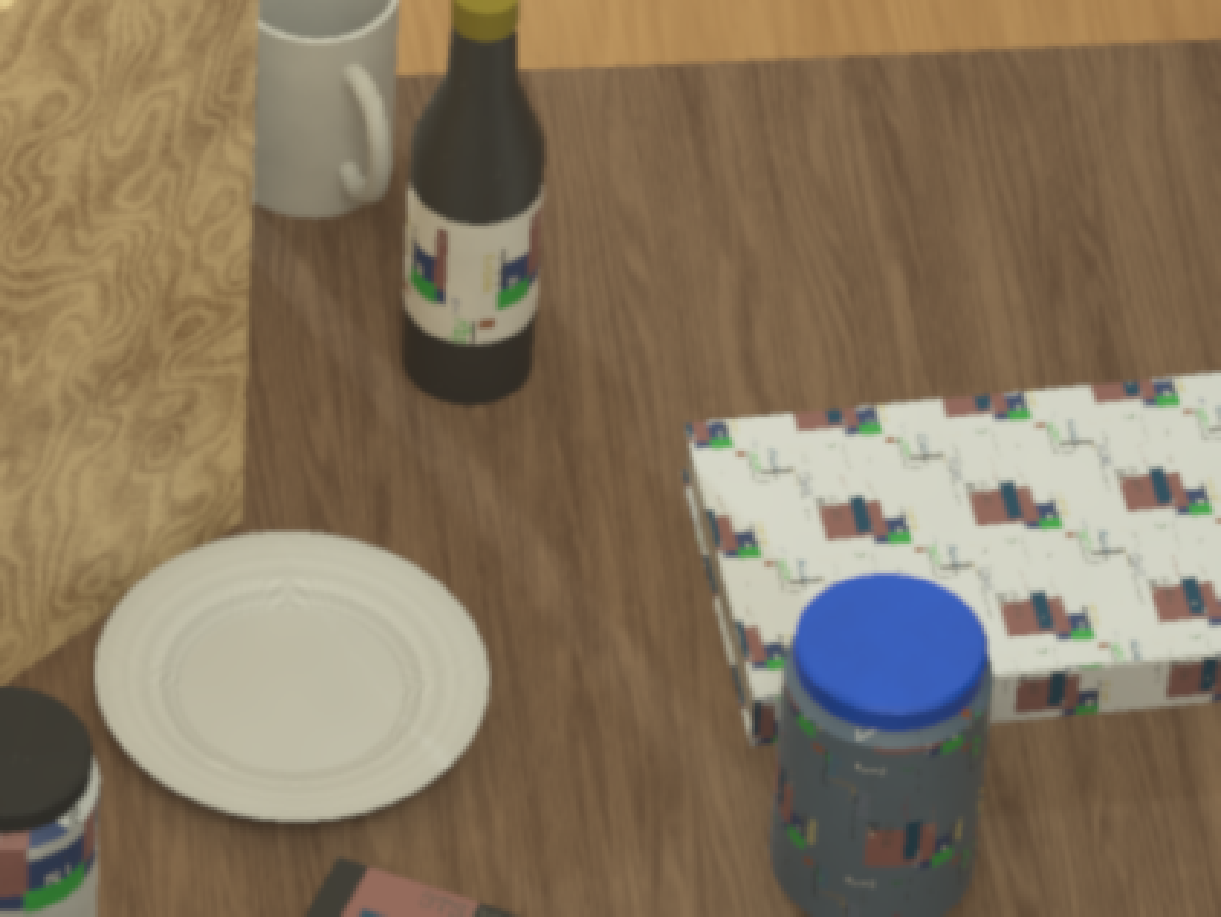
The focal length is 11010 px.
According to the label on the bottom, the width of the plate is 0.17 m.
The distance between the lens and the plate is 4.8 m.
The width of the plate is 0.17 m.
